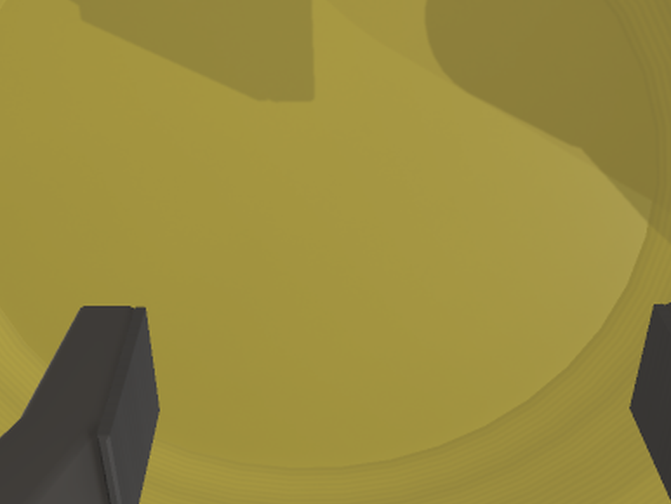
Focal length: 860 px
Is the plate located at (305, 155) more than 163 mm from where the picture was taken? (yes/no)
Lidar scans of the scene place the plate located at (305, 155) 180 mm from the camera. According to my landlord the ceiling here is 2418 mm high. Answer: yes
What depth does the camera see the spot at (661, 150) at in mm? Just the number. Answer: 180
